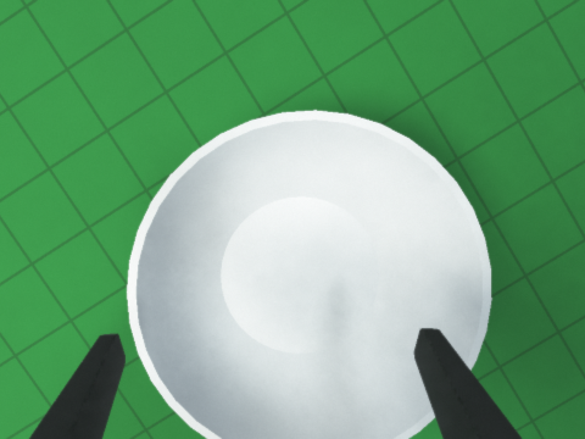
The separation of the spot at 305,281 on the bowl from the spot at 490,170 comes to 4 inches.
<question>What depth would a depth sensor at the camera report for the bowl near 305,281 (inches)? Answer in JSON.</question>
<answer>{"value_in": 7}</answer>
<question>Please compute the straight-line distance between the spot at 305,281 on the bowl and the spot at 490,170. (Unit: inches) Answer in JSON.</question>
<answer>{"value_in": 4}</answer>
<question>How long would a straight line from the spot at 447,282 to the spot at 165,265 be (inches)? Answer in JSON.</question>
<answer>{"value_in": 5}</answer>
